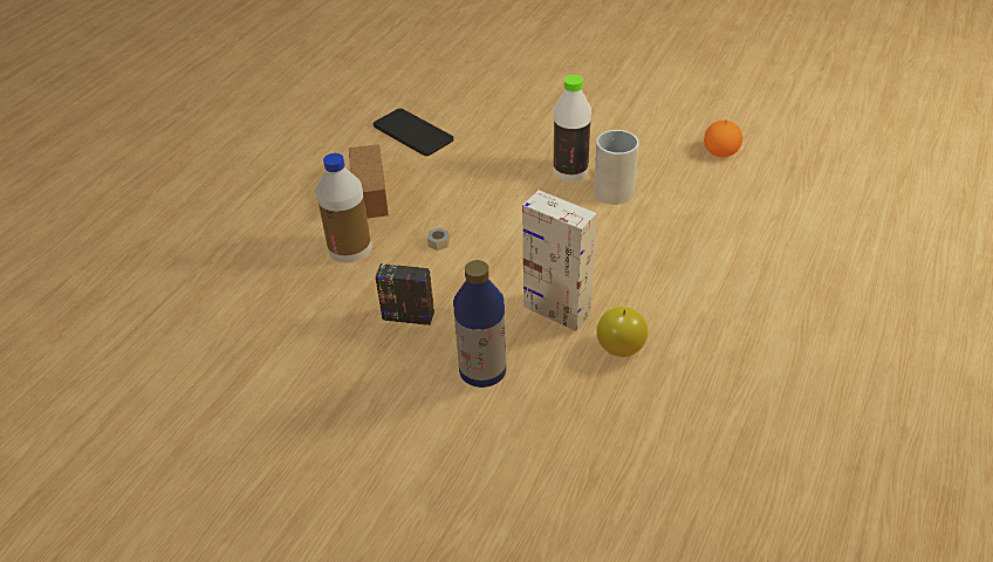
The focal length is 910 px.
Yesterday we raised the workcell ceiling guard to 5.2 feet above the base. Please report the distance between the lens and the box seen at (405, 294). 4.2 feet
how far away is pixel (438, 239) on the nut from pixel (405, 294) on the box 0.6 feet
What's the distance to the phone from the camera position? 5.5 feet
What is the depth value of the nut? 4.7 feet
